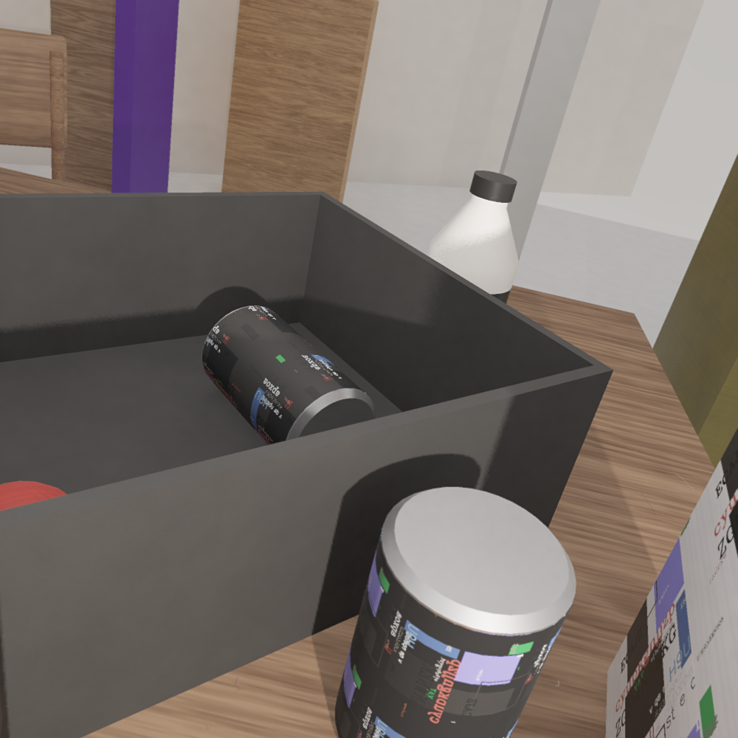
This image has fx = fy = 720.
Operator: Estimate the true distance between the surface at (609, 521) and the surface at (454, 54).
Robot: about 4.15 m
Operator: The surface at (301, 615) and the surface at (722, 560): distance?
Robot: about 0.183 m
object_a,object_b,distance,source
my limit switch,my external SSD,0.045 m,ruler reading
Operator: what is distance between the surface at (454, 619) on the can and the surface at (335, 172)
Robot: about 3.378 m
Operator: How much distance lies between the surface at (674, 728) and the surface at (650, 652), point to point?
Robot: about 0.056 m
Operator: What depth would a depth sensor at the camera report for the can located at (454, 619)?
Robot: about 0.237 m
